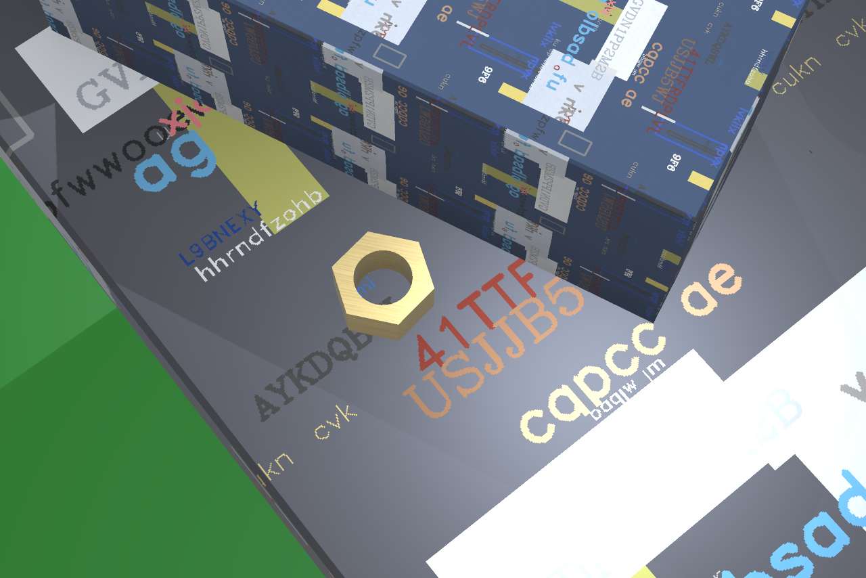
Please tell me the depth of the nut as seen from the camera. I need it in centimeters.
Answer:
About 42.3 cm.
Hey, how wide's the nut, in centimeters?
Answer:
About 2.6 cm.
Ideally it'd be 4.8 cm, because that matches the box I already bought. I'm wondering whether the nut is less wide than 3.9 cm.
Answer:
Yes.
